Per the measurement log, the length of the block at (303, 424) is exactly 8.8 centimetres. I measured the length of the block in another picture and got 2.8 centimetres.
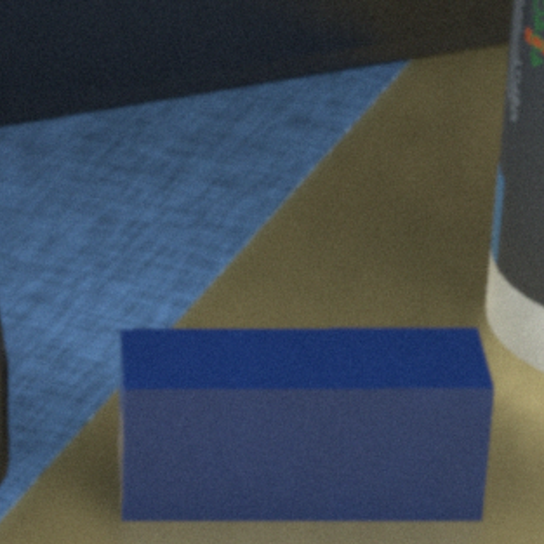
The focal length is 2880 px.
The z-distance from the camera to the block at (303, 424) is 68.4 centimetres.
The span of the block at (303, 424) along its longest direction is 8.8 centimetres.
